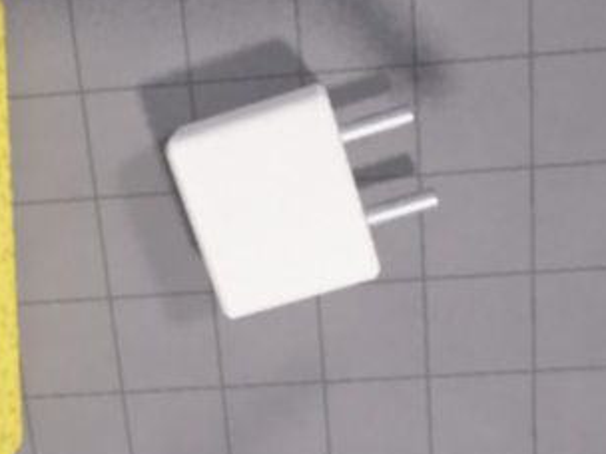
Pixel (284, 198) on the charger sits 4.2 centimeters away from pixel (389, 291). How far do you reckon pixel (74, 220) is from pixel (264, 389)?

~6.1 centimeters.

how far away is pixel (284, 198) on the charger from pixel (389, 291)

4.2 centimeters.

